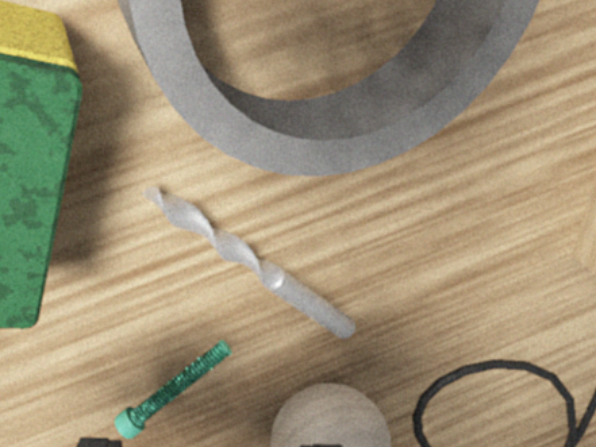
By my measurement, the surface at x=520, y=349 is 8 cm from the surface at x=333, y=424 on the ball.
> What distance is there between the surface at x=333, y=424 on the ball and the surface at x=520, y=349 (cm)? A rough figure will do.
8 cm.
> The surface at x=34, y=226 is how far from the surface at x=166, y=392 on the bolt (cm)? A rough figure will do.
Roughly 7 cm.
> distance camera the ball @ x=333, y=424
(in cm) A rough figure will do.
Roughly 16 cm.
